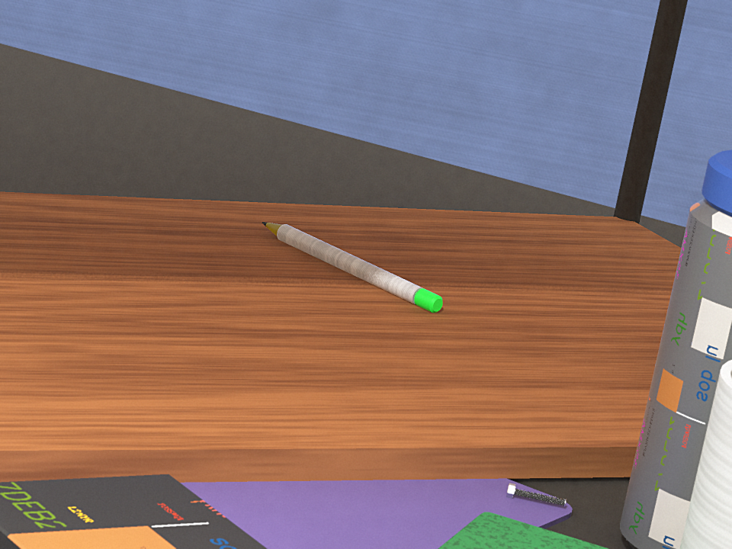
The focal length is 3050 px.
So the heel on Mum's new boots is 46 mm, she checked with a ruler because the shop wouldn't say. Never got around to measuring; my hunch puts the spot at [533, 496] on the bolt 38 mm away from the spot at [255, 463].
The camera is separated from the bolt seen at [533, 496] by 1098 mm.
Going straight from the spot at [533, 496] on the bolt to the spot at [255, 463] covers 105 mm.
